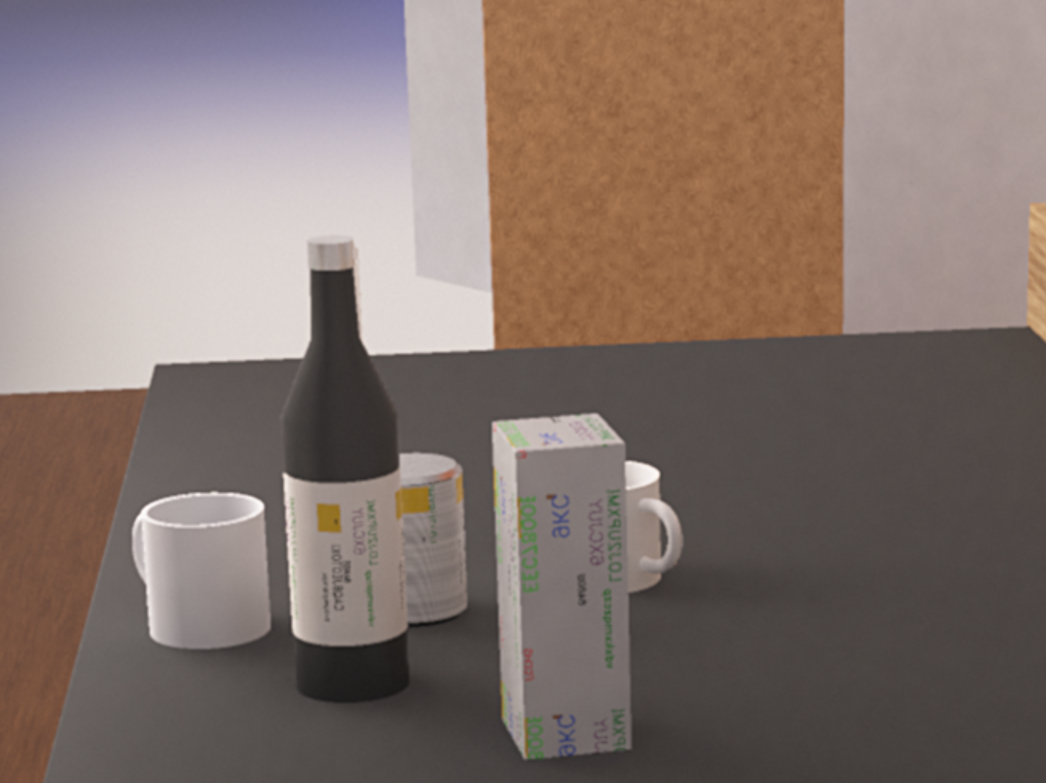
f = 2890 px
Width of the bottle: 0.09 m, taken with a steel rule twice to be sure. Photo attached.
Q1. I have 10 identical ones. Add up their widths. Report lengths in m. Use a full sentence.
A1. Going by the figure you gave, it's 0.9 m.

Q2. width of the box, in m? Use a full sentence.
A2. The span of the box from edge to edge is 0.1 m.

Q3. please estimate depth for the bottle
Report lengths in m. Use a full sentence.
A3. Along the camera's viewing axis, the bottle is 2.28 m out.

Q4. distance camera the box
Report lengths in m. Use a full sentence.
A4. The box has a depth from the camera of 2.16 m.

